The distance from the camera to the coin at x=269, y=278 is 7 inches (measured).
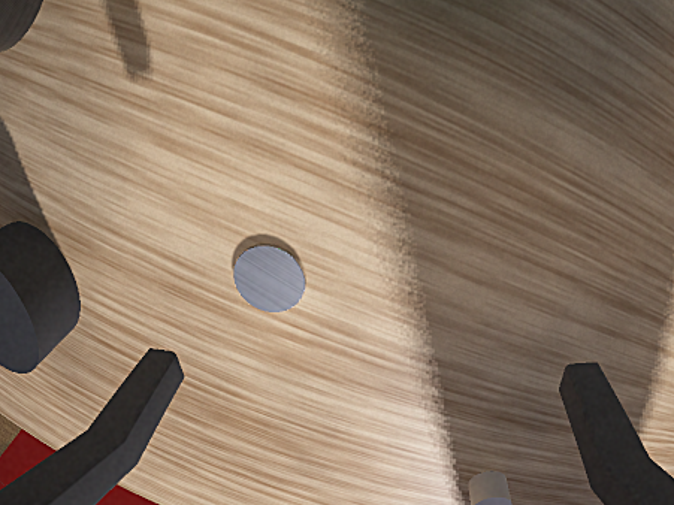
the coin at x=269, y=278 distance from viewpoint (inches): 7
